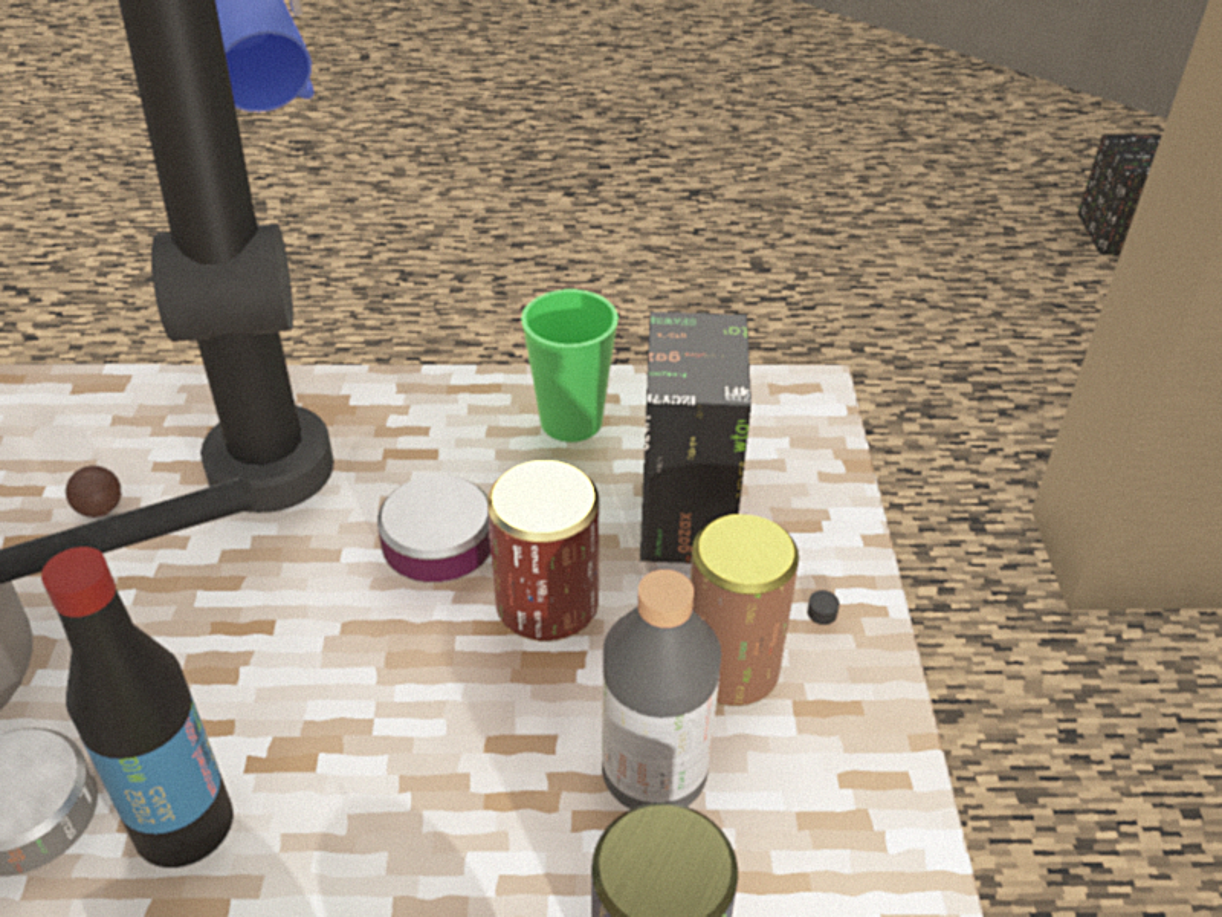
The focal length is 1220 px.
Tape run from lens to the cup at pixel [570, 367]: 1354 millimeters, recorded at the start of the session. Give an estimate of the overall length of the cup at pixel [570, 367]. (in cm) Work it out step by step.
Distance from the camera = 135.4 cm (from the question)
Endpoints: (569, 291), (569, 440)
Apparent size = 440 - 291 = 149 px
Physical size = distance from the camera * apparent size / focal length = 135.4 * 149 / 1220 = 16.5 cm
